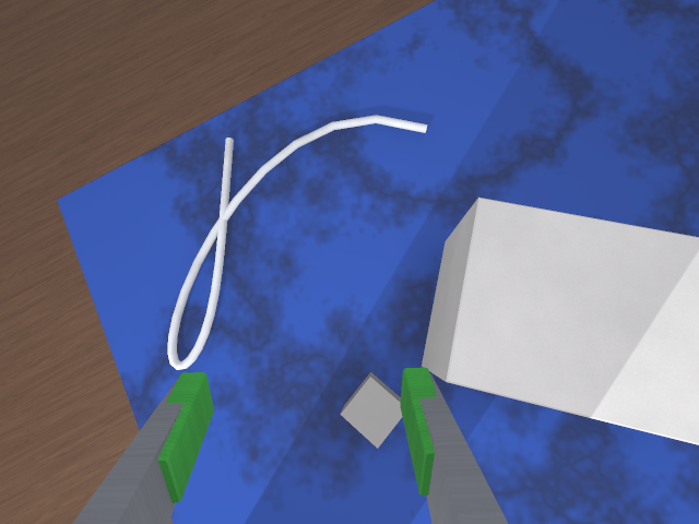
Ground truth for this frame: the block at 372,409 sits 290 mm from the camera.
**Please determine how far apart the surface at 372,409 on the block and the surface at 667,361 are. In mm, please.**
191 mm

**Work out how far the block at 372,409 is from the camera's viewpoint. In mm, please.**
According to the information above, 290 mm.

